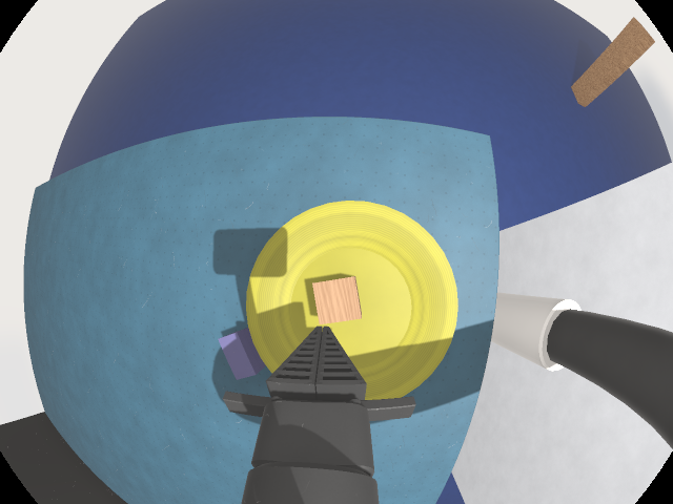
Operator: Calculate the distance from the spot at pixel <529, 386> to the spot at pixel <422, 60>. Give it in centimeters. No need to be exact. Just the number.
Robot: 173
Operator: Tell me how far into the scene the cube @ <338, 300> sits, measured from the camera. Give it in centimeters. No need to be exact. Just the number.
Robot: 20
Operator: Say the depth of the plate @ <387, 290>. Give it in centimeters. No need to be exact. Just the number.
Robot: 23
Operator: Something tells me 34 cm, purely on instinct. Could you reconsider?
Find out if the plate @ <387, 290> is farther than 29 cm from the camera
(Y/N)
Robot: N.
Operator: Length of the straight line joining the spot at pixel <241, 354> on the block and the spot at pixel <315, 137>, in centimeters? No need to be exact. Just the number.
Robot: 25
